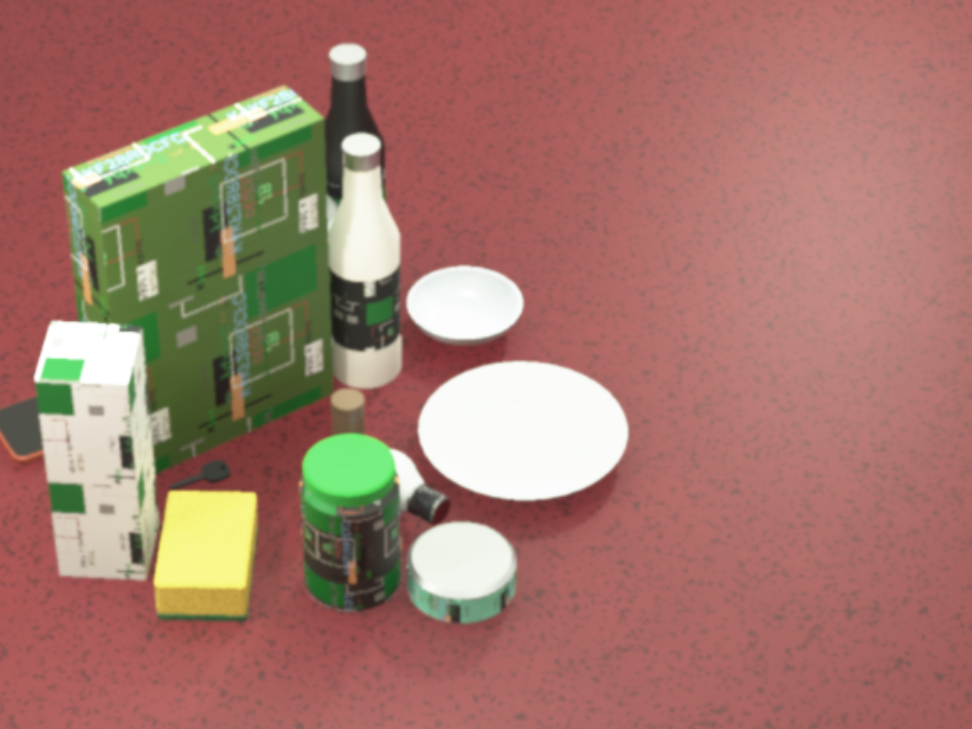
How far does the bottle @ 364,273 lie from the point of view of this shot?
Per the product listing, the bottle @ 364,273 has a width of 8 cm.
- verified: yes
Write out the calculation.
True span ≈ 8.0 cm (from the question)
Edge pixels: (330, 260), (399, 260)
Span in pixels = 399 − 330 = 69 px
Focal length ≈ 2700 px
Depth = focal length × true span ÷ span in pixels = 2700 × 8.0 ÷ 69 = 313.0 cm
